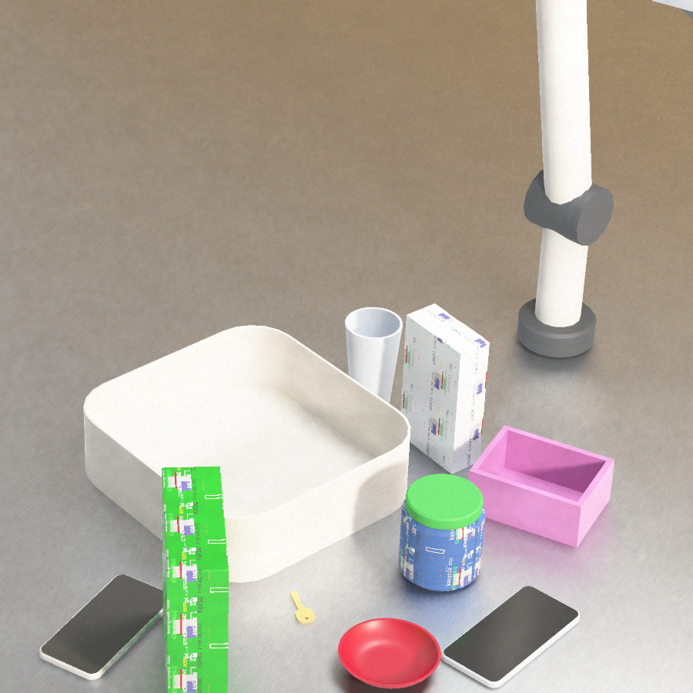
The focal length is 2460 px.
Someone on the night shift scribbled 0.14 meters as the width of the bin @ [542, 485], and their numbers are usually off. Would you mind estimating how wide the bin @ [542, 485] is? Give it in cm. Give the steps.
Distance ≈ 274.7 cm
Opposite edges: (474, 463), (604, 506)
Size in pixels = √((604 − 474)² + (506 − 463)²) = 137 px
Physical size = distance × size in pixels / focal length = 274.7 × 137 / 2460 = 15.3 cm
